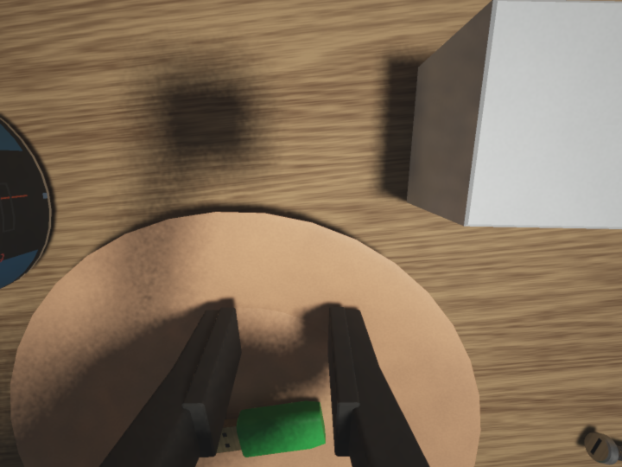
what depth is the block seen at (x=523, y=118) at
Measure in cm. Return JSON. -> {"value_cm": 6.6}
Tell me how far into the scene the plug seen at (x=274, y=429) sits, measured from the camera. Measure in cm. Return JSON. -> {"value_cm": 12.1}
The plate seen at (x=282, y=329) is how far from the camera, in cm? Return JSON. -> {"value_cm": 12.3}
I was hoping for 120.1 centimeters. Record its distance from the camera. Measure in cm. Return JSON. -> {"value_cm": 12.3}
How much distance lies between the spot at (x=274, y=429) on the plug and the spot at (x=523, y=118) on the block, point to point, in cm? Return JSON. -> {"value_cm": 12.9}
